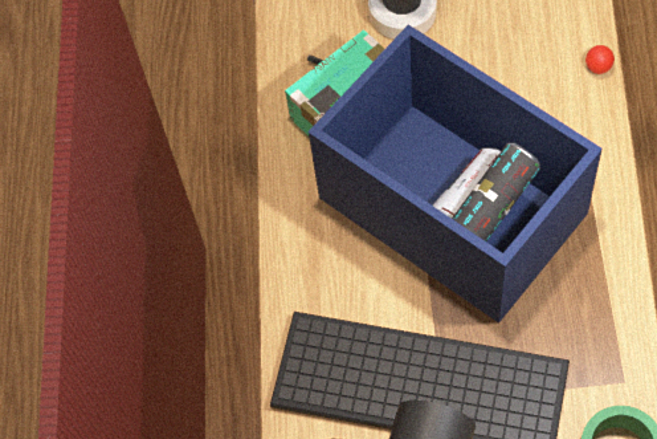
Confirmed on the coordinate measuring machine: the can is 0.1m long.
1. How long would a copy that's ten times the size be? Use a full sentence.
That would be 1m.
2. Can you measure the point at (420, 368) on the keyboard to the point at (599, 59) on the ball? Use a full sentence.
In the real scene, the point at (420, 368) on the keyboard and the point at (599, 59) on the ball are separated by 0.42m, point to point.
